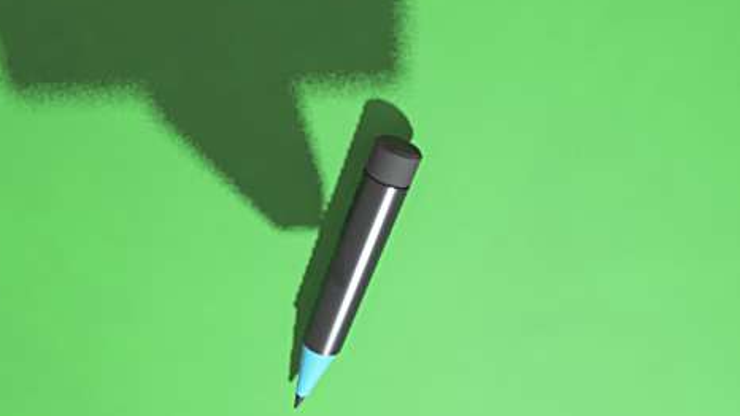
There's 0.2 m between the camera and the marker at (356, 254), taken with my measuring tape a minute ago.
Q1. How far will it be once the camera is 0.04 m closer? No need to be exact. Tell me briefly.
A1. Going by the figure you gave, it's 0.16 m.

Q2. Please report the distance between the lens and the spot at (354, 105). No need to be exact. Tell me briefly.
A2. The depth is 0.19 m.

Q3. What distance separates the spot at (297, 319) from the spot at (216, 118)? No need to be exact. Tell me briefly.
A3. 0.1 m

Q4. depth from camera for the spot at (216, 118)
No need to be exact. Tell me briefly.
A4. Depth: 0.19 m.

